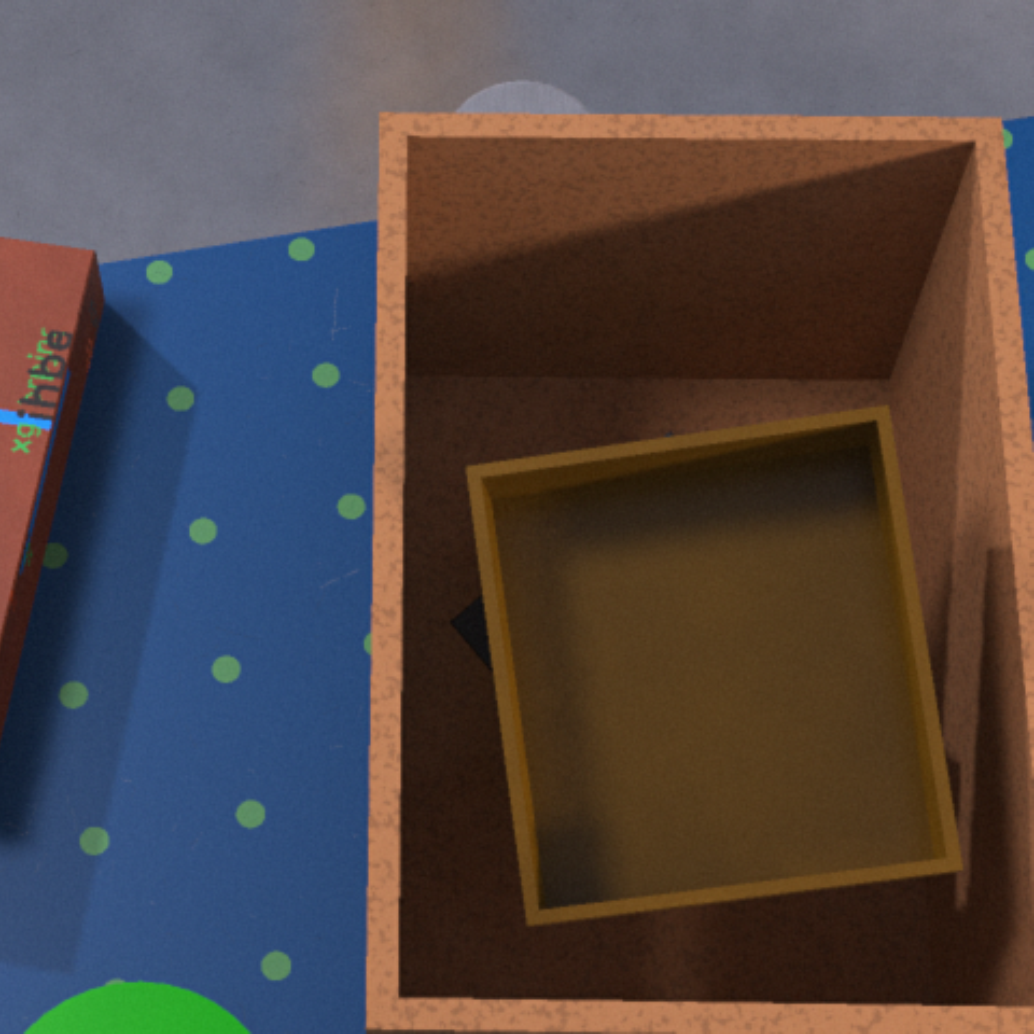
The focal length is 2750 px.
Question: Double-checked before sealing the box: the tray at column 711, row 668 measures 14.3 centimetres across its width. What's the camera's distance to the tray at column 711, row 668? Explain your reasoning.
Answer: Actual size = 14.3 cm (given)
Edges: (499, 699), (925, 638)
Size in the image = √((925 − 499)² + (699 − 638)²) = 430 px
Depth = focal length × actual size ÷ size in the image = 2750 × 14.3 ÷ 430 = 91.5 cm
